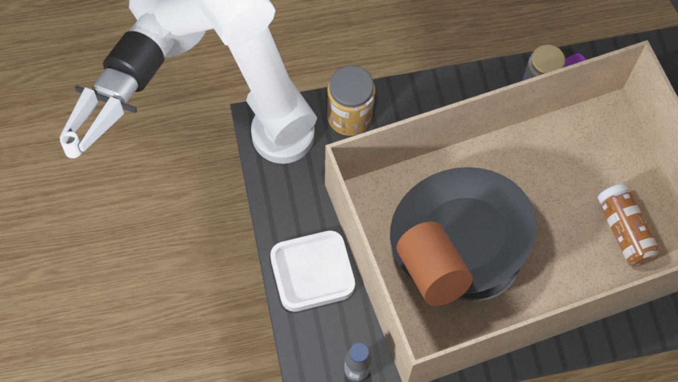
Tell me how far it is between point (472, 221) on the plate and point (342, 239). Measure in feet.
As the crow flies, point (472, 221) on the plate to point (342, 239) is 0.8 feet.
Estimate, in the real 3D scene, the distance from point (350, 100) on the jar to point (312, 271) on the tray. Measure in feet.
The vector from point (350, 100) on the jar to point (312, 271) on the tray has a length of 1 foot.
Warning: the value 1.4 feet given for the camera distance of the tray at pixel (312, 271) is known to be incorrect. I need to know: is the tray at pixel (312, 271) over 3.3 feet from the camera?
Yes
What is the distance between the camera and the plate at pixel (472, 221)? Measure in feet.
The plate at pixel (472, 221) sits 6.7 feet from the camera.
